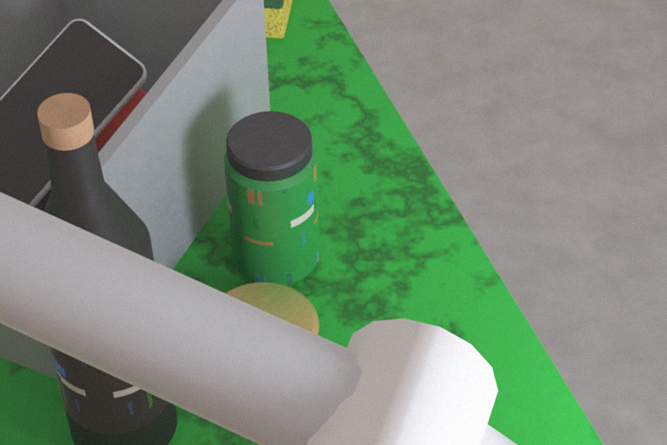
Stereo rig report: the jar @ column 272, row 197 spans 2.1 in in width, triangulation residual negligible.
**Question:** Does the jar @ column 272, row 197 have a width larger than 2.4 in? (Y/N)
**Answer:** N.

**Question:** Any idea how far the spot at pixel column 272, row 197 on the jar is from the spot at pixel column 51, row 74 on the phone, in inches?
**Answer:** 5.9 in.

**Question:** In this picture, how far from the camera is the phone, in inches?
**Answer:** 35.5 in.

